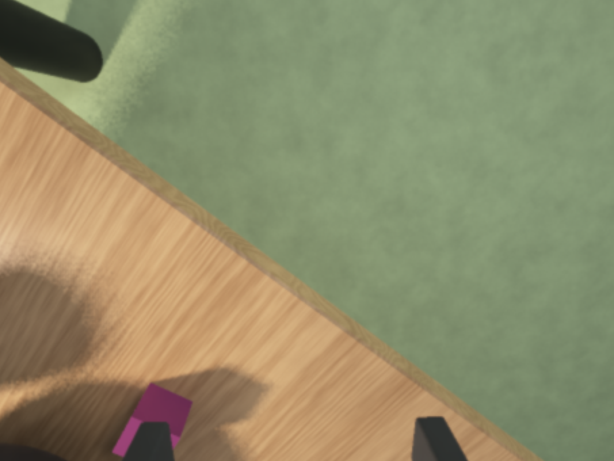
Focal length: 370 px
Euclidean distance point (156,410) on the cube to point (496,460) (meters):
0.25
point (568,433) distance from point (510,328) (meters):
0.406
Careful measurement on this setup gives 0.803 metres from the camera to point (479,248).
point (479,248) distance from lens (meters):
0.803
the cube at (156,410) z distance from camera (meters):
0.204
